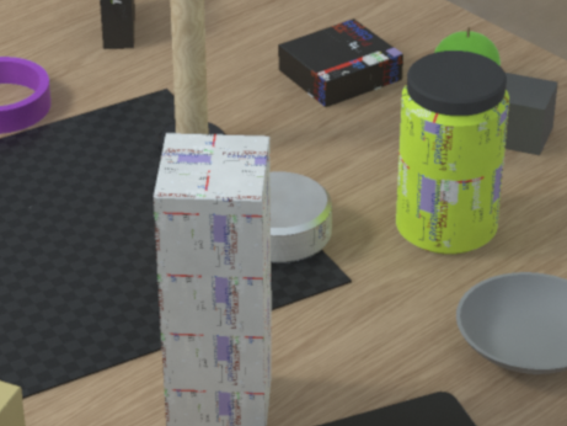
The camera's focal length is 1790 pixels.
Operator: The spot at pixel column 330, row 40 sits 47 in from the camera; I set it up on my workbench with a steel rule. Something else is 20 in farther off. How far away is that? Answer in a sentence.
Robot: It works out to 67 in.
